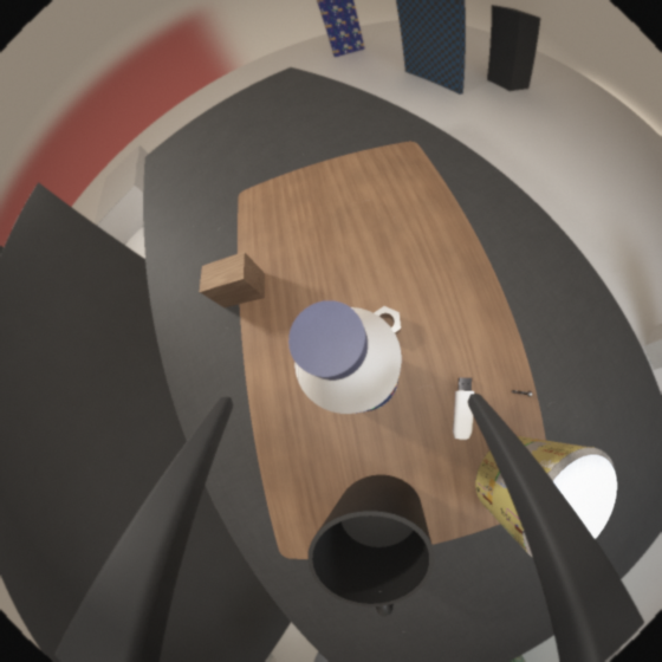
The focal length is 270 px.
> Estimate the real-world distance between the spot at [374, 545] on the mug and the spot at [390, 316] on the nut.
Approx. 216 mm.
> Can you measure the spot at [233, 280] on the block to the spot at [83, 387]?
Approx. 474 mm.
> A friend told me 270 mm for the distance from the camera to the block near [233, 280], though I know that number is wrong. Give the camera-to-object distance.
Approx. 246 mm.
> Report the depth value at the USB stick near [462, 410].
Approx. 202 mm.
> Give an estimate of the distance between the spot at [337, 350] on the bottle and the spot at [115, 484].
Approx. 553 mm.
